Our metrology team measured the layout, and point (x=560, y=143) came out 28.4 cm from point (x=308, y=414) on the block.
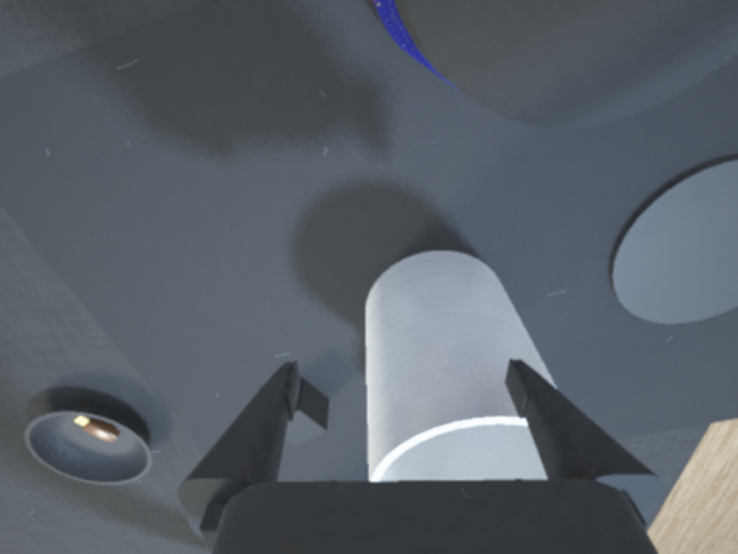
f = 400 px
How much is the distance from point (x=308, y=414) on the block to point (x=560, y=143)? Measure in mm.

284

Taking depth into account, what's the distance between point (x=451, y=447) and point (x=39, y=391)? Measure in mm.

379

